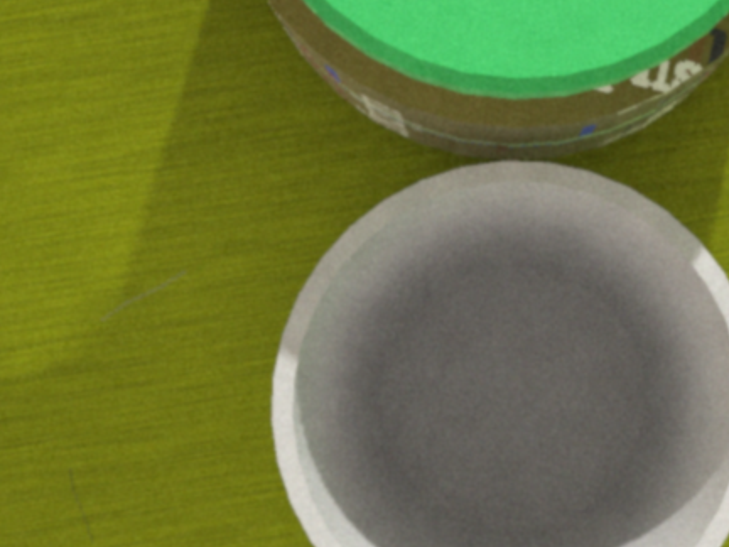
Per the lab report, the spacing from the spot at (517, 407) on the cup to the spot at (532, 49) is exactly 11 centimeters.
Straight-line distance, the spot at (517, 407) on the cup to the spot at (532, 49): 11 centimeters.
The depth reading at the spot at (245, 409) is 52.6 centimeters.
